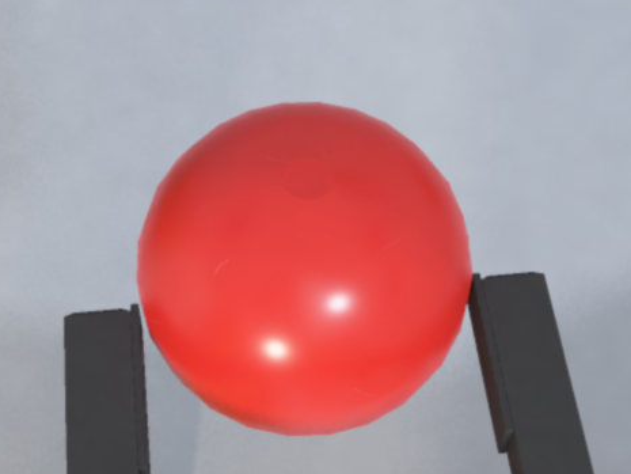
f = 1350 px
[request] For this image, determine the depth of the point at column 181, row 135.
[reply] 1156 millimetres.
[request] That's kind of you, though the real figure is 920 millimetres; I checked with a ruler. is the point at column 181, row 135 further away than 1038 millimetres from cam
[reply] No.
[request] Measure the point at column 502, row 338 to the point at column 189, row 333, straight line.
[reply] 51 millimetres.
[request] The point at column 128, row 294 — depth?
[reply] 902 millimetres.
